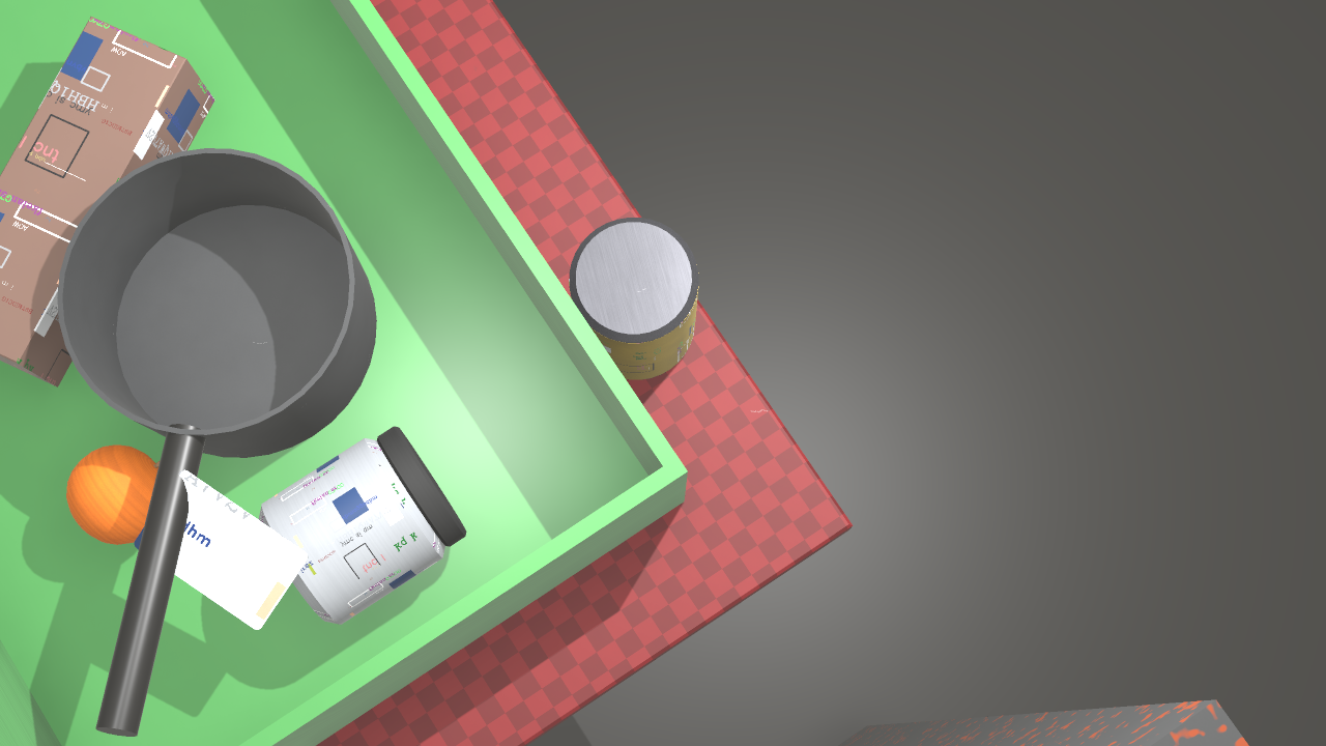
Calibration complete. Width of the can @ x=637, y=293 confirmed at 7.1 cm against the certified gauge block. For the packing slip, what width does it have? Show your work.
True size ≈ 7.1 cm, as given
Answer: 7.1 cm
